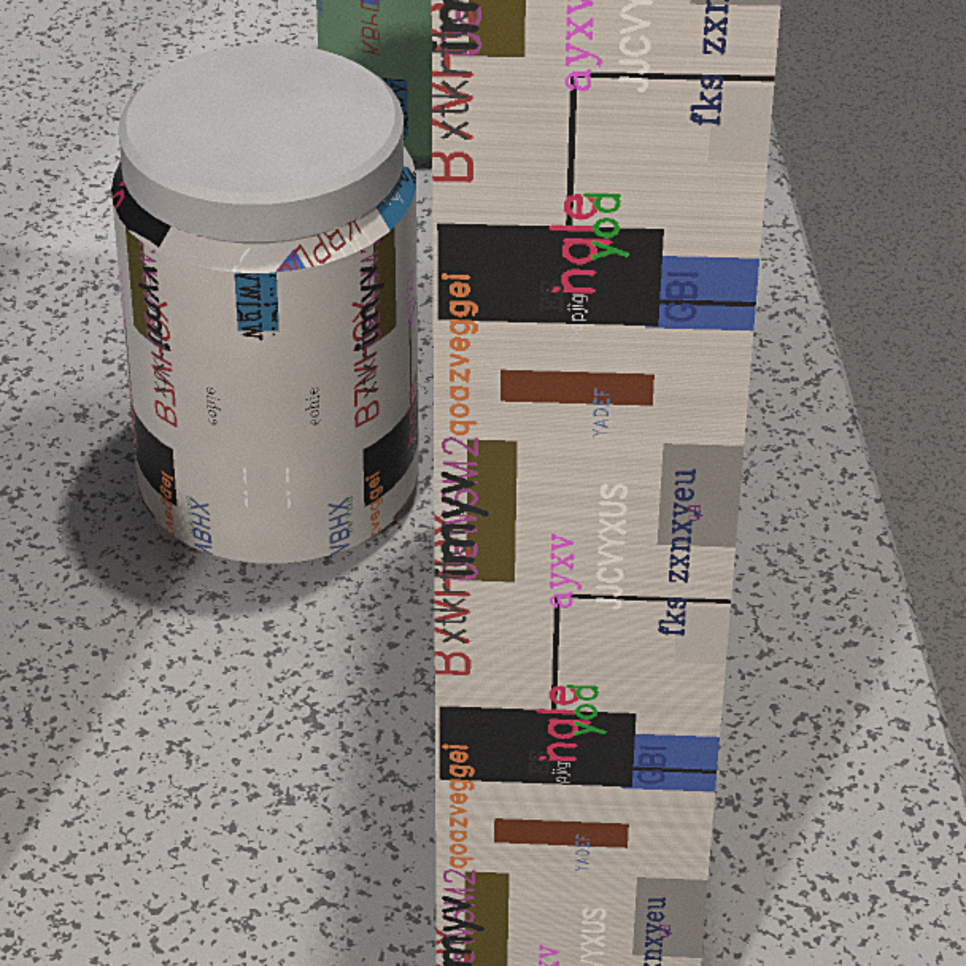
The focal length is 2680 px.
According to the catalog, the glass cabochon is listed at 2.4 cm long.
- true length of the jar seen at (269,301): 13.5 cm.
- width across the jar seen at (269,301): 7.4 cm.
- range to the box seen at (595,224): 44.9 cm.
